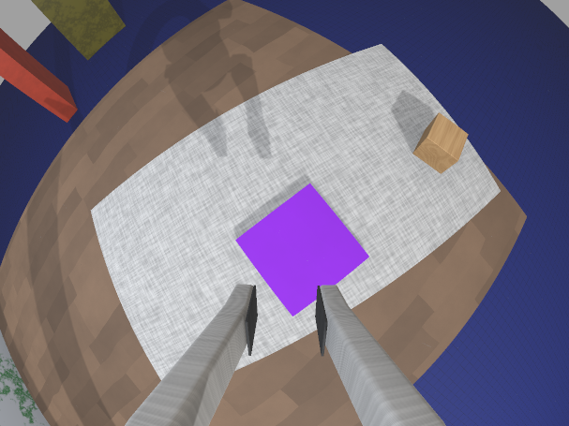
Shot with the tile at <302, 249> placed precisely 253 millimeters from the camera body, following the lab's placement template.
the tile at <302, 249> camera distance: 253 millimeters
